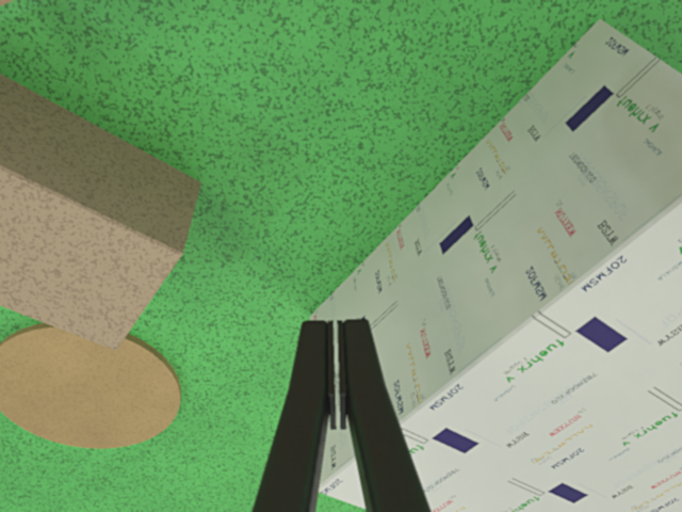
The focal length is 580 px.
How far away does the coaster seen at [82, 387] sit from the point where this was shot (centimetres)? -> 29.7 cm
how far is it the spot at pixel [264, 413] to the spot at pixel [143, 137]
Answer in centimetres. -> 17.2 cm
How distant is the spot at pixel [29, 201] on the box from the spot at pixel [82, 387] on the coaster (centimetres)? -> 14.9 cm
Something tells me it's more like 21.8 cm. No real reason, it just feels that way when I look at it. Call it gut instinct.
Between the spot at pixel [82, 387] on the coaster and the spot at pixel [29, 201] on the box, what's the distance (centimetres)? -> 14.9 cm
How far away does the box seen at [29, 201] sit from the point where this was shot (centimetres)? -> 17.9 cm
